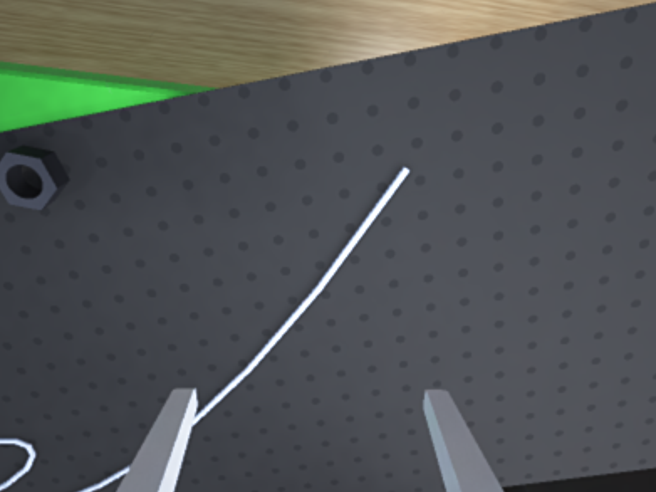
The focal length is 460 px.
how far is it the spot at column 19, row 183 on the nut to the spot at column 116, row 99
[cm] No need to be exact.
6
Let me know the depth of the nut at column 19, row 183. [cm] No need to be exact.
21
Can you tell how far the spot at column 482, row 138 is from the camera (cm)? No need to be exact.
22
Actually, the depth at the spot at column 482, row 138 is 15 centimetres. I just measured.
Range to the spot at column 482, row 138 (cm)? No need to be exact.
15
